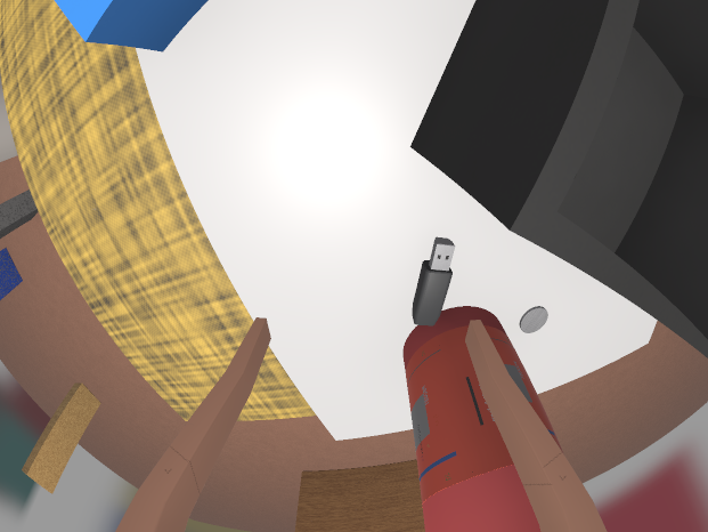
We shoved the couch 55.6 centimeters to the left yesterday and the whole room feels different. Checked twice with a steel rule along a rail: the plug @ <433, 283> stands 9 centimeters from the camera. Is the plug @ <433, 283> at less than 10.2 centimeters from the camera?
Yes
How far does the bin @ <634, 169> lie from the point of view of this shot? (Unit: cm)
7.2 centimeters
